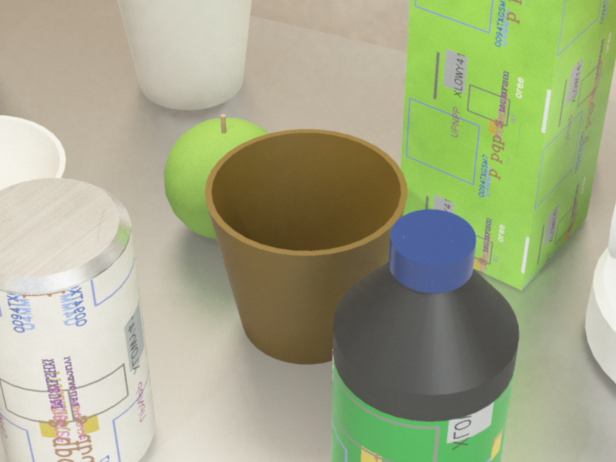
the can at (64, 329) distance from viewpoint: 46.6 centimeters
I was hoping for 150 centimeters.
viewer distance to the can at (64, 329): 46.6 centimeters
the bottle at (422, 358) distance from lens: 43.8 centimeters
